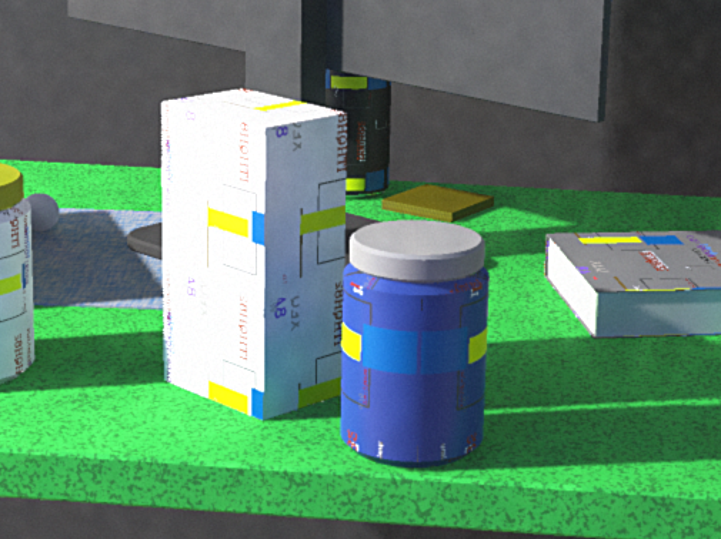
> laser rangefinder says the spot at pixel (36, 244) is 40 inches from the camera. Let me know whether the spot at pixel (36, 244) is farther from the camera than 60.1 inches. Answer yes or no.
no
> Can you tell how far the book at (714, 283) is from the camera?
35.2 inches
